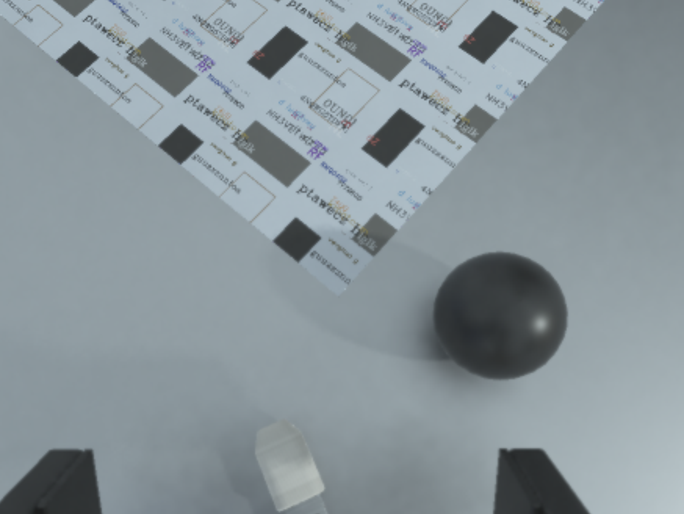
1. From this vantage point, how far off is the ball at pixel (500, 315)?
Approximately 14.2 cm.
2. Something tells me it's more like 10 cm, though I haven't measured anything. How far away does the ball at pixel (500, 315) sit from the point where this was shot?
Approximately 14.2 cm.
